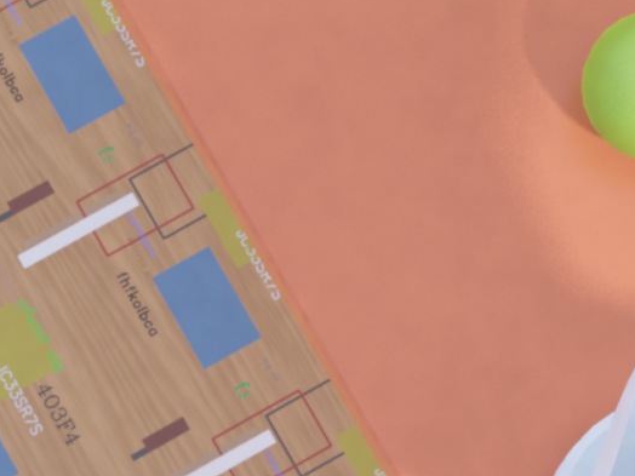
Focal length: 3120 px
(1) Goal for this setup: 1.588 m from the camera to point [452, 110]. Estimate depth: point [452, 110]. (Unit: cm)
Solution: 129.5 cm
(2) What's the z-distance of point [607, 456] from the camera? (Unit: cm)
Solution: 115.3 cm
